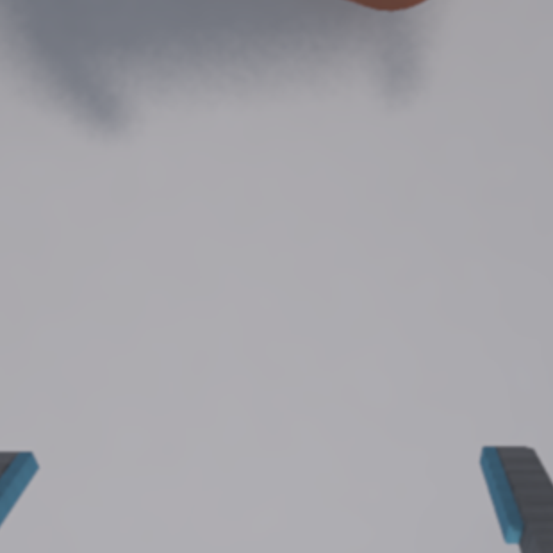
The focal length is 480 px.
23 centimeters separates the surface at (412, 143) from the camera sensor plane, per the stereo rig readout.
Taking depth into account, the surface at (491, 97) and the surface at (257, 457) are 26.9 centimeters apart.
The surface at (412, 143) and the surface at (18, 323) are 21.4 centimeters apart.
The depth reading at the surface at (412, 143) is 23 centimeters.
